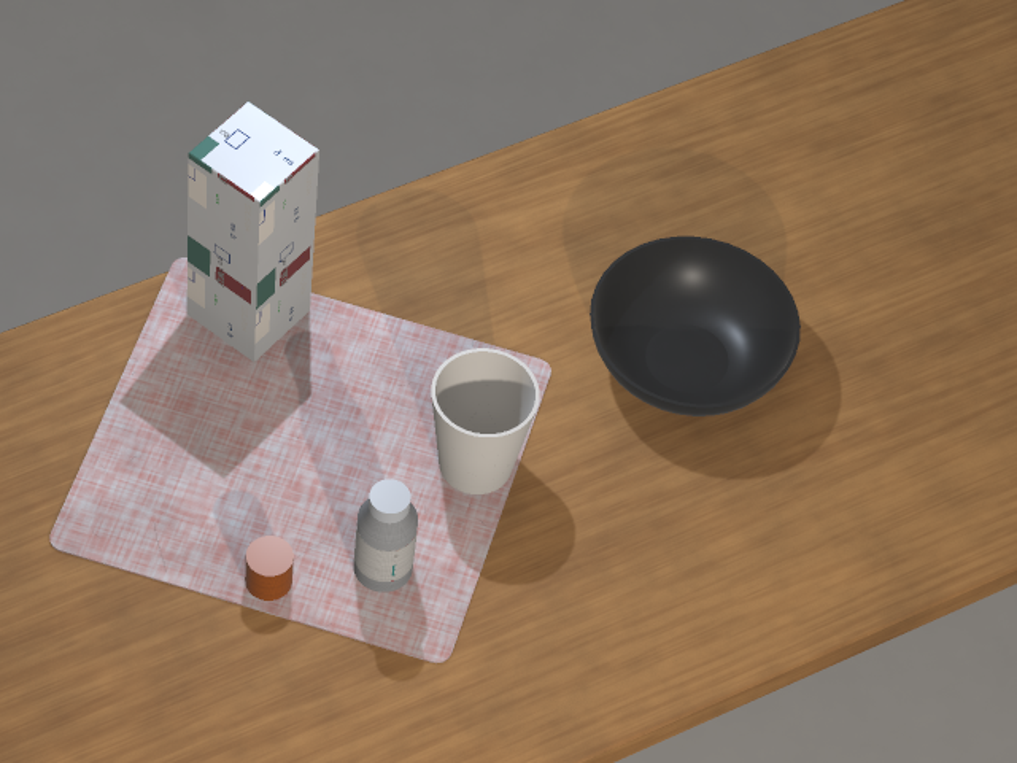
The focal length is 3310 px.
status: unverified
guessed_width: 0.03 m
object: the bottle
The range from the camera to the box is 2.45 m.
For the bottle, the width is 0.04 m.
